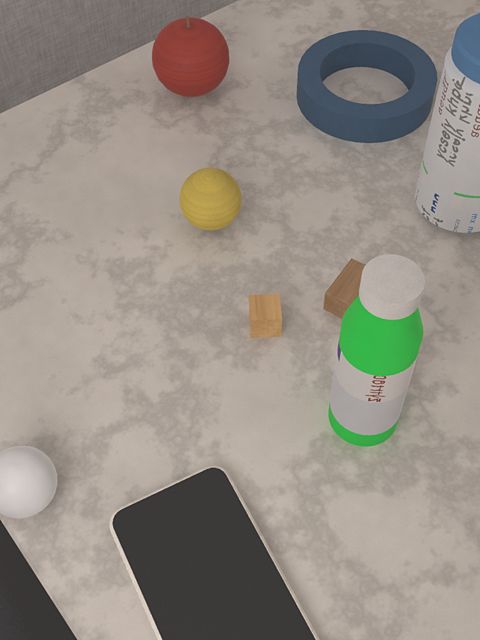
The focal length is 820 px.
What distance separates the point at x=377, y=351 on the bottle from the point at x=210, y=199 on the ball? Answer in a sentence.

A straight line from the point at x=377, y=351 on the bottle to the point at x=210, y=199 on the ball would be 19.8 centimetres long.

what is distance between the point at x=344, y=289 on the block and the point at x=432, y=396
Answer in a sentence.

The point at x=344, y=289 on the block and the point at x=432, y=396 are 8.9 centimetres apart.

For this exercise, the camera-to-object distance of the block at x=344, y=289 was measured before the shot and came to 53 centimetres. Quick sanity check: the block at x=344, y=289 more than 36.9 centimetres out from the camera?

Yep

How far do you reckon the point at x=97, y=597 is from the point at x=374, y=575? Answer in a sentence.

A string stretched from the point at x=97, y=597 to the point at x=374, y=575 would measure 14.8 centimetres.

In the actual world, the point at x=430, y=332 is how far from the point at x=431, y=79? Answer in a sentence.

The vector from the point at x=430, y=332 to the point at x=431, y=79 has a length of 22.6 centimetres.

